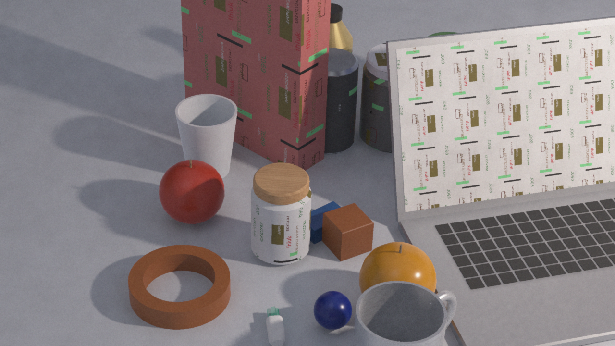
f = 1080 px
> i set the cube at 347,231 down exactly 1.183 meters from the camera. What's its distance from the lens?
It's 1.183 meters, as stated.
